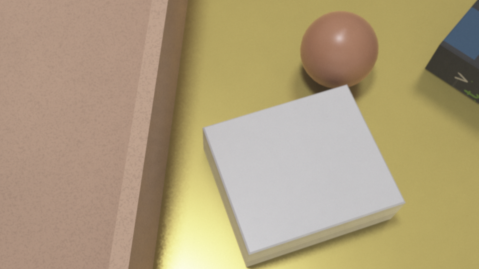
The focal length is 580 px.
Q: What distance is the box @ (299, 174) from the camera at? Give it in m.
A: 0.287
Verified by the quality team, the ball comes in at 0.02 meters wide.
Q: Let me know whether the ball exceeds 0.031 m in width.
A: No.
